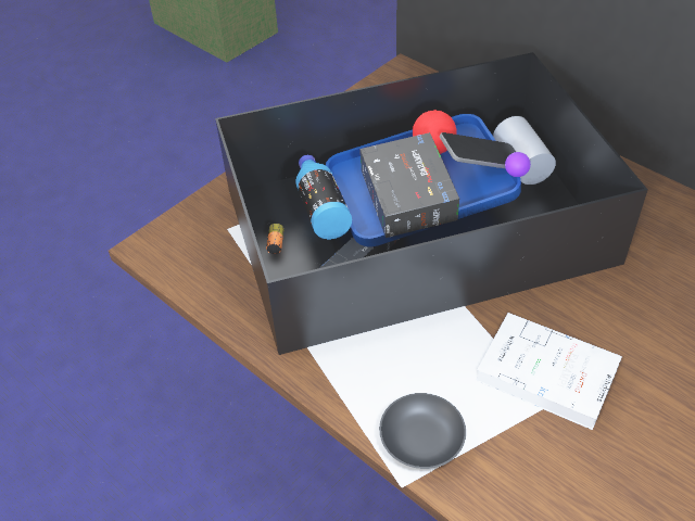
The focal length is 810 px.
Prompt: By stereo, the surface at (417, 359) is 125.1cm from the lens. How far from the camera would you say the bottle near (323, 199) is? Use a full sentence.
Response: The scene depth at the bottle near (323, 199) is 133.2cm.

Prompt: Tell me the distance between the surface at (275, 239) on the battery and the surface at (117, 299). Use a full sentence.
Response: Going straight from the surface at (275, 239) on the battery to the surface at (117, 299) covers 133.5cm.

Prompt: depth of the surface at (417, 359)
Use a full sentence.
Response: The surface at (417, 359) sits 125.1cm from the camera.

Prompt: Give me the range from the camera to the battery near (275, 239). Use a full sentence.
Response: Along the camera's viewing axis, the battery near (275, 239) is 139.9cm out.

